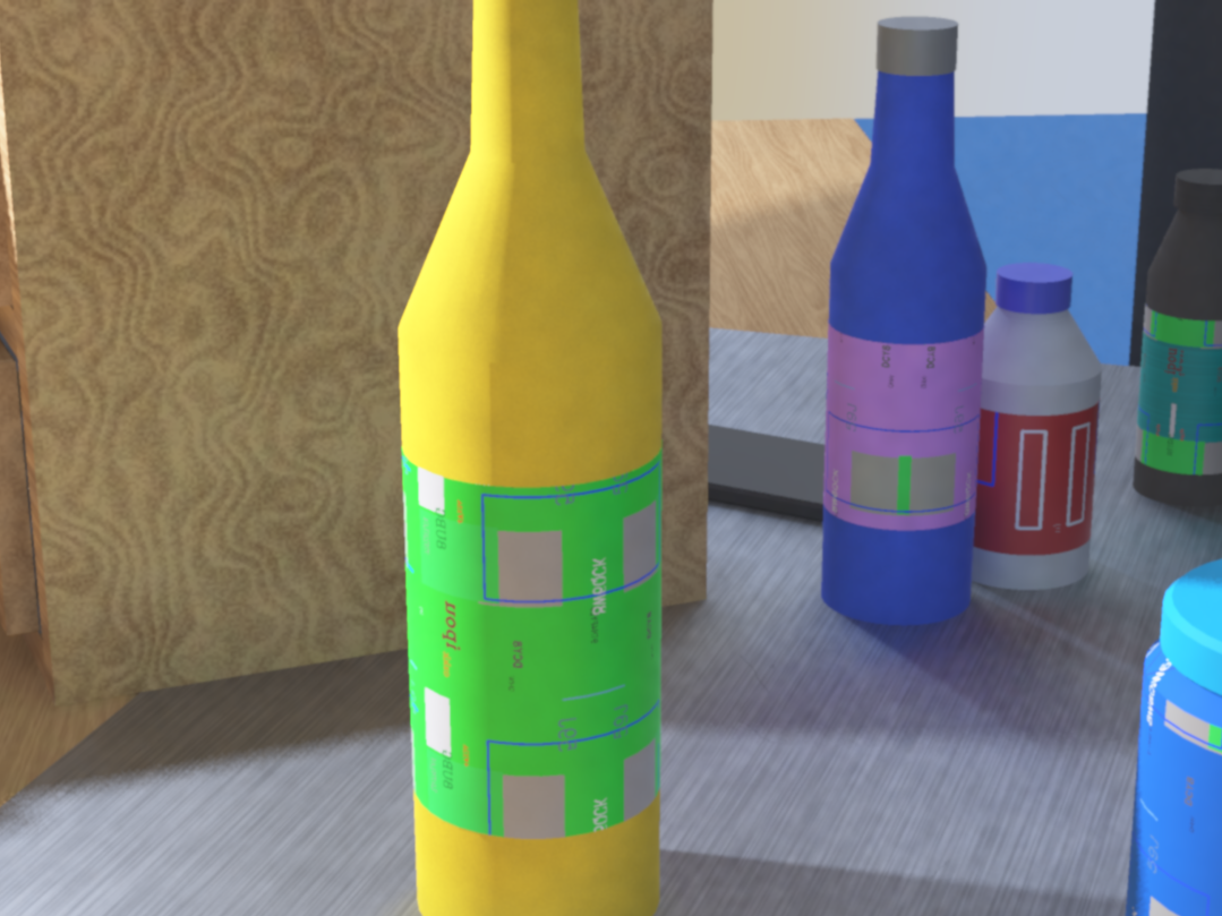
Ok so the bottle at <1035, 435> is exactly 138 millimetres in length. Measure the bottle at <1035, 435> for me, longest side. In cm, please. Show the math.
Actual size ≈ 13.8 cm (as stated)
There's nothing to calculate: the length is 13.8 cm.
